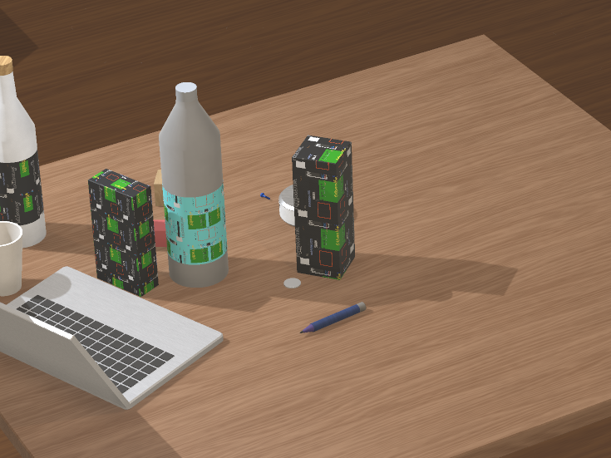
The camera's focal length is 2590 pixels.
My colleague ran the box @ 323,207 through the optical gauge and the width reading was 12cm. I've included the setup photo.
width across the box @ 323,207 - 12cm.
